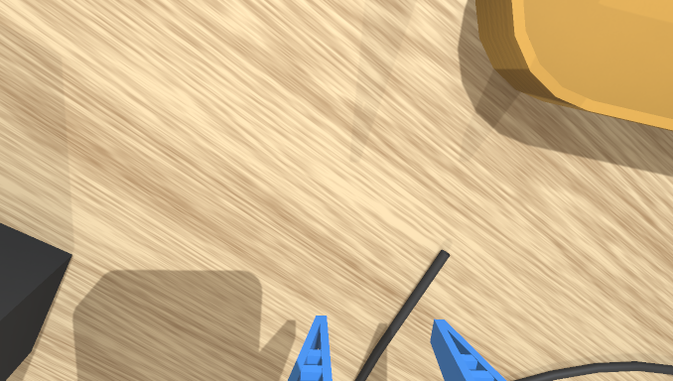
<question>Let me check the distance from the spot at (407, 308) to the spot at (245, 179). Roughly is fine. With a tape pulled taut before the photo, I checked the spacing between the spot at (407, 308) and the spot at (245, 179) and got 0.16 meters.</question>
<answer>0.16 meters</answer>
